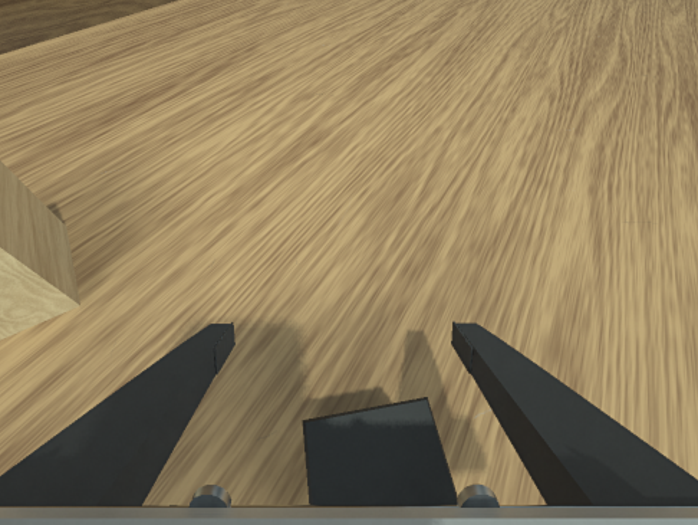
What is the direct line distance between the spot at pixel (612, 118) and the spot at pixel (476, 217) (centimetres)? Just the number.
18.5
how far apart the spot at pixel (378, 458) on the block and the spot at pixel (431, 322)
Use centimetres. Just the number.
7.1
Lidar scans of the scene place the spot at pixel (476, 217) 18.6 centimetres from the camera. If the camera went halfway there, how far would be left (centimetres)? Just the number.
9.3
